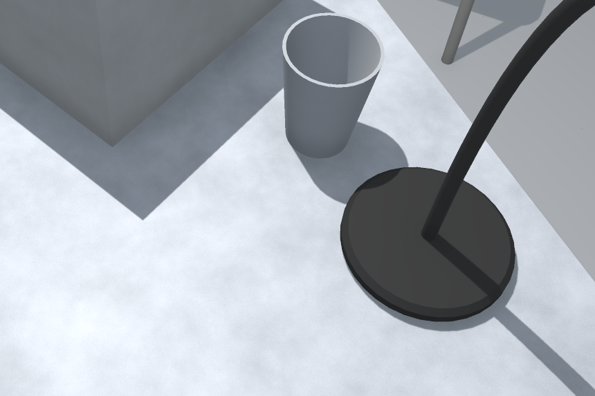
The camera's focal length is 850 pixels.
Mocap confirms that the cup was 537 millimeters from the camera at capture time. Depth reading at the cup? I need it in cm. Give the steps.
Distance ≈ 53.7 cm (your figure)
There's nothing to calculate: the depth is 53.7 cm.
